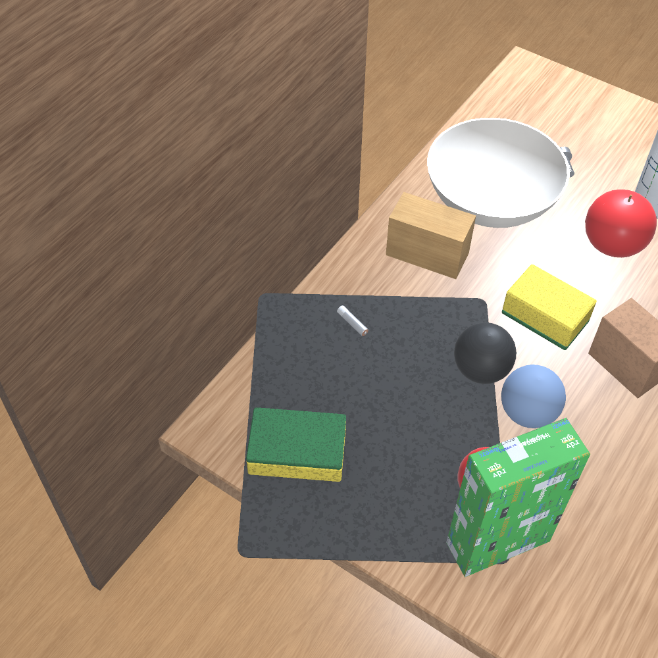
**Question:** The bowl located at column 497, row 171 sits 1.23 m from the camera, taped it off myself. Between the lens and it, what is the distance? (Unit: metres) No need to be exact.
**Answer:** The scene depth at the bowl located at column 497, row 171 is 1.23 m.

